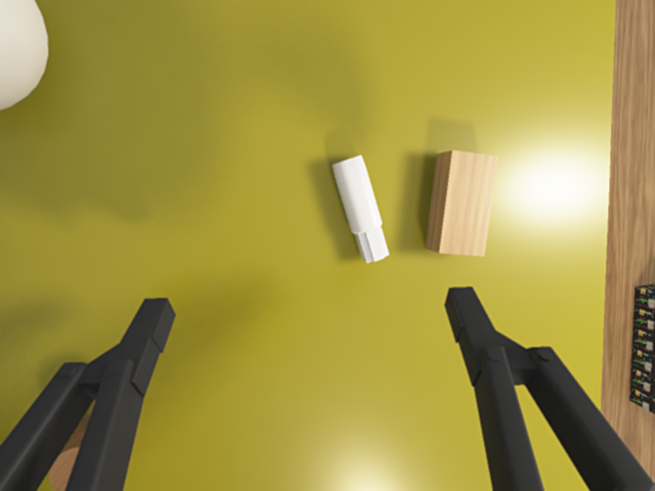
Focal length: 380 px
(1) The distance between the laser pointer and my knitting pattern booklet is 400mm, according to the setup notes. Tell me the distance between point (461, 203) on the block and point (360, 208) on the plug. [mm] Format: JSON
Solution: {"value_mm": 49}
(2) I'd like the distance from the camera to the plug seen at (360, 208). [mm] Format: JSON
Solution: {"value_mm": 173}
